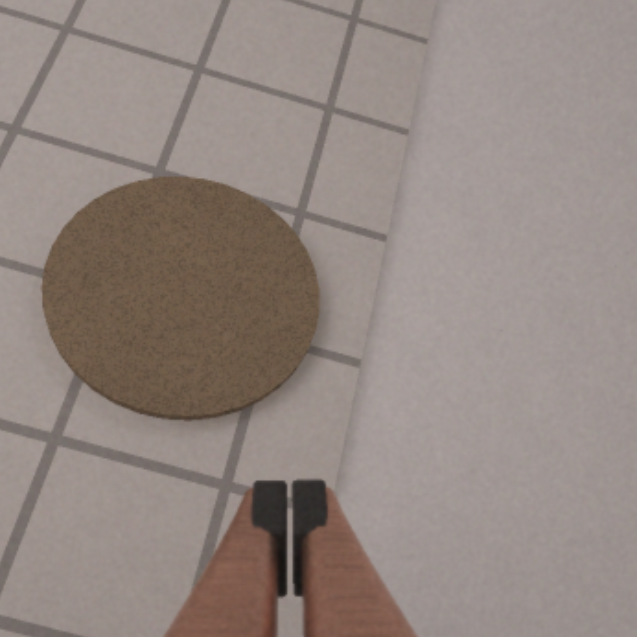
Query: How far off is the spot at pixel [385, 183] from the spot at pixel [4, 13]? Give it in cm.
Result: 16.8 cm.
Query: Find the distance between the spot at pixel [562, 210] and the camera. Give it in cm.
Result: 33.1 cm.
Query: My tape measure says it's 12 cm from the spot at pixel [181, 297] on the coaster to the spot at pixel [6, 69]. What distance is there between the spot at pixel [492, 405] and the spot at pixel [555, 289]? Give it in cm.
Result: 6 cm.
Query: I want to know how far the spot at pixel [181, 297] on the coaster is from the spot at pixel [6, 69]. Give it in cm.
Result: 12 cm.
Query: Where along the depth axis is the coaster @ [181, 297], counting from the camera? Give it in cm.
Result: 26.4 cm.
